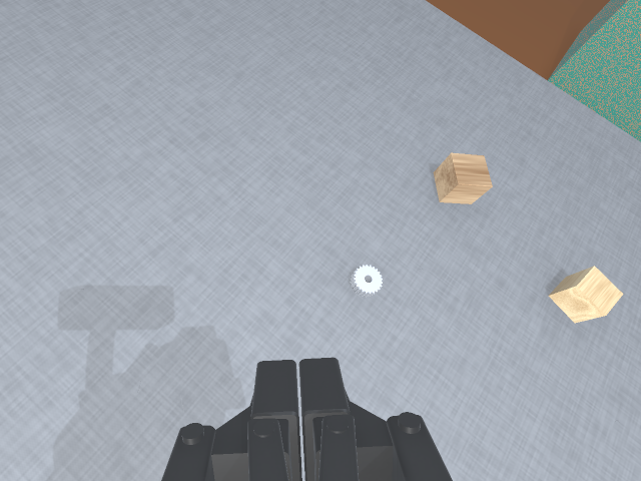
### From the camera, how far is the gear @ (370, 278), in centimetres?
32.6

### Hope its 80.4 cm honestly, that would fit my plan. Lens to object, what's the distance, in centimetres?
32.6

